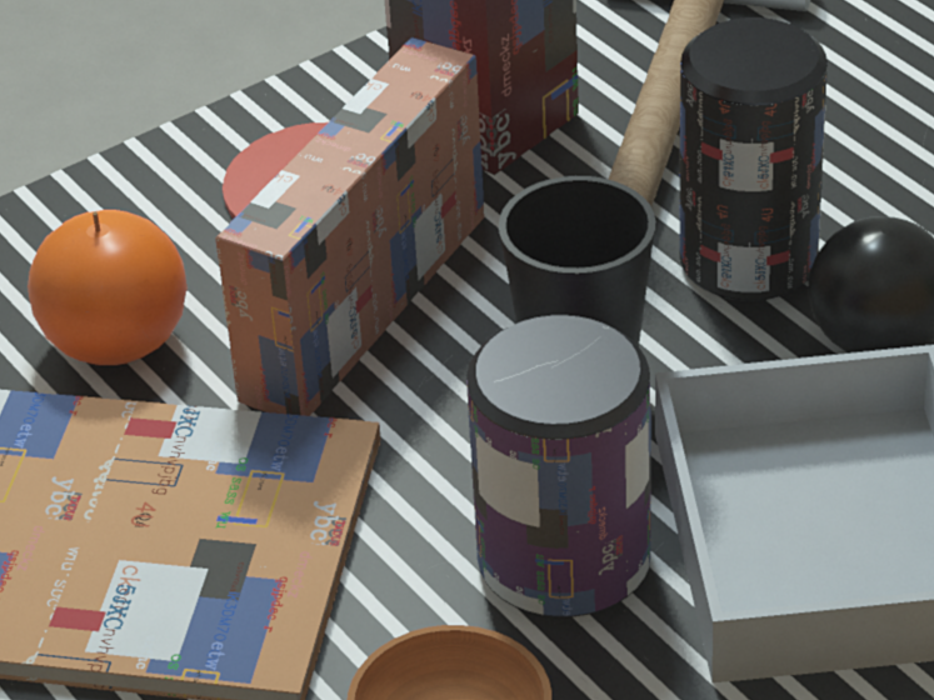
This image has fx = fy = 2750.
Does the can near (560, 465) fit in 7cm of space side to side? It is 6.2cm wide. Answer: yep
